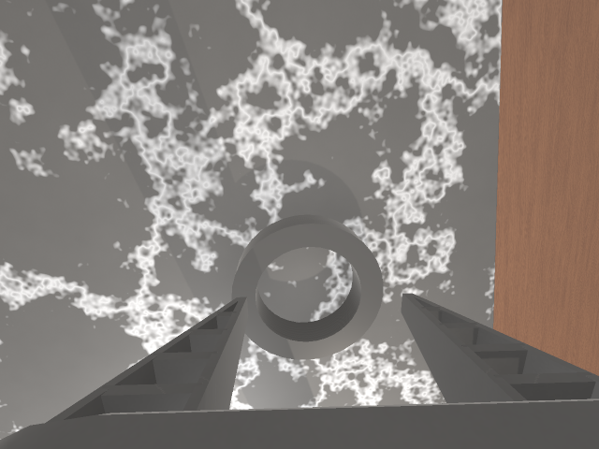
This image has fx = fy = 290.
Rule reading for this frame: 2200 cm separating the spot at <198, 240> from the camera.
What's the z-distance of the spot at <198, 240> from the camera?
About 21.1 cm, going by the photo. Is 2200 cm a typo?

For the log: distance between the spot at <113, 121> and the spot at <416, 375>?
31.7 cm

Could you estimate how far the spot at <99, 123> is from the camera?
18.4 cm

